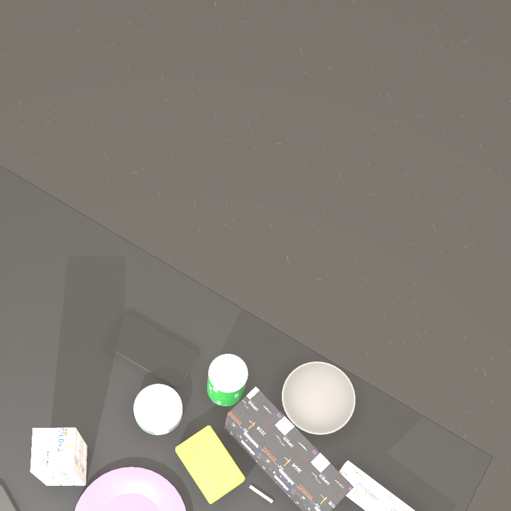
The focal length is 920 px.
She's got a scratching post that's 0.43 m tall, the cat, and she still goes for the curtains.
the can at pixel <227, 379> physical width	0.06 m
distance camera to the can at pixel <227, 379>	1.52 m
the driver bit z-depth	1.57 m
